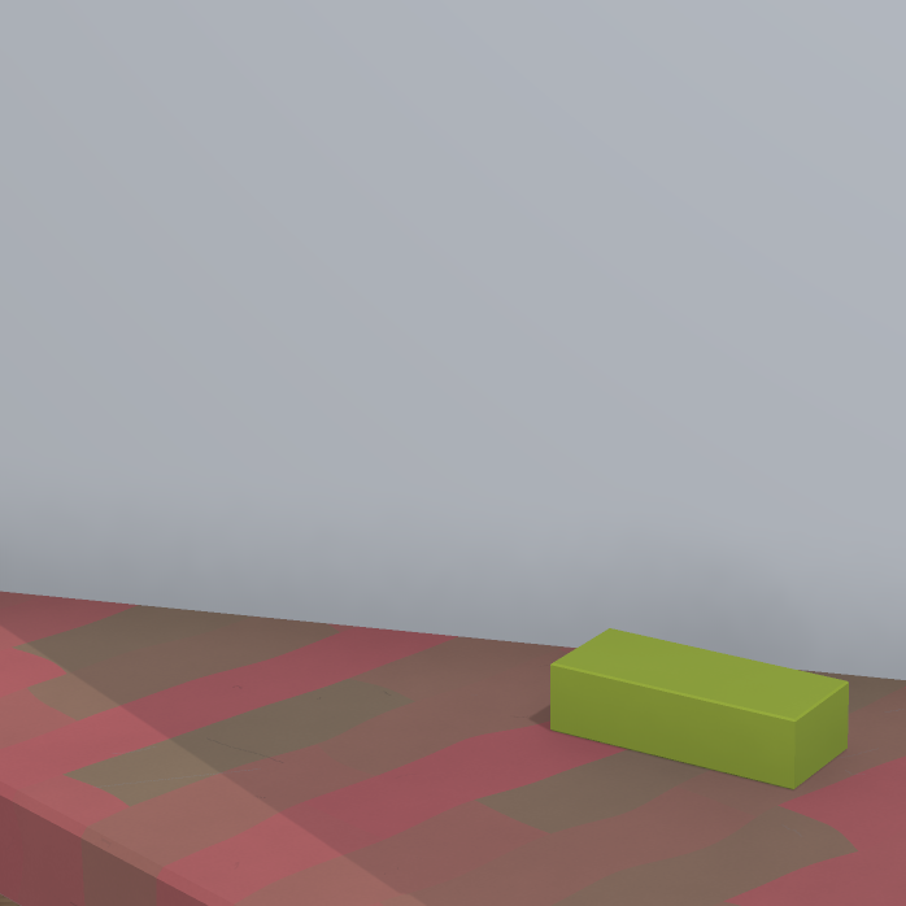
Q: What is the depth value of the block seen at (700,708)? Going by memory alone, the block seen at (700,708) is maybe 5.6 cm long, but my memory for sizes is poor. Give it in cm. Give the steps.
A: Physical size ~ 7.3 cm
Endpoints: (551, 675), (846, 741)
Size in pixels = sqrt((846 - 551)**2 + (741 - 675)**2) = 302 px
Focal length ~ 3060 px
Distance from the camera = focal length * physical size / size in pixels = 3060 * 7.3 / 302 = 74.0 cm
